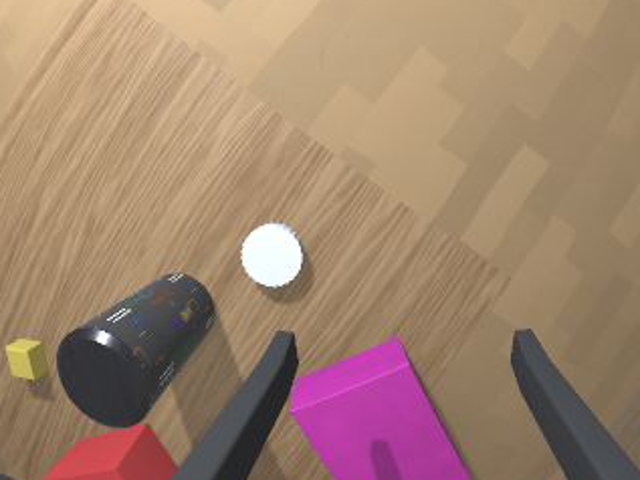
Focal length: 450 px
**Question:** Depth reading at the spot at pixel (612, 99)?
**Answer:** Approx. 292mm.

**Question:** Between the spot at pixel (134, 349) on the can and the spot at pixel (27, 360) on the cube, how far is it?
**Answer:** Approx. 201mm.

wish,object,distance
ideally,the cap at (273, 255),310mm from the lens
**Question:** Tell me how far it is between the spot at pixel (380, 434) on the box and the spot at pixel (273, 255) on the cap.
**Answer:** Approx. 139mm.

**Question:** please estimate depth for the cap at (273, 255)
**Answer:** Approx. 302mm.

